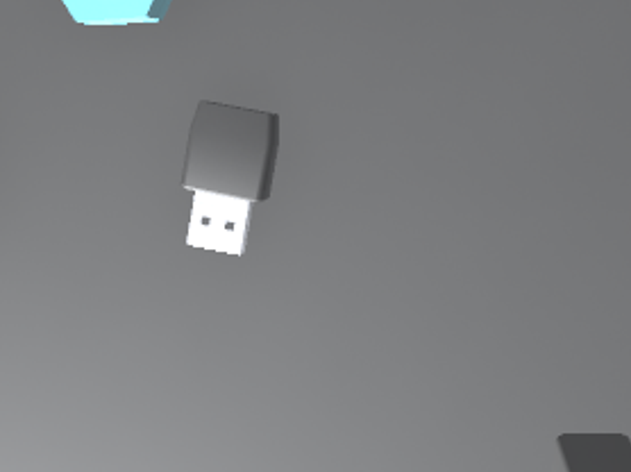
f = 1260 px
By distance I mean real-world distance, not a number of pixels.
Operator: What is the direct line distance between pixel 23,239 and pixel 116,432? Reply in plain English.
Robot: Between pixel 23,239 and pixel 116,432, the distance is 4.8 centimetres.
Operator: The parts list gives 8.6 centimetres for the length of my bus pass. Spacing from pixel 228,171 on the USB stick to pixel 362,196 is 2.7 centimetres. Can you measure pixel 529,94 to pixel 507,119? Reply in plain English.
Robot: In the real scene, pixel 529,94 and pixel 507,119 are separated by 0.6 centimetres, point to point.
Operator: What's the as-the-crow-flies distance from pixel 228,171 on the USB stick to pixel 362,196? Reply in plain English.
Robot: The segment joining pixel 228,171 on the USB stick and pixel 362,196 has a length of 2.7 centimetres.
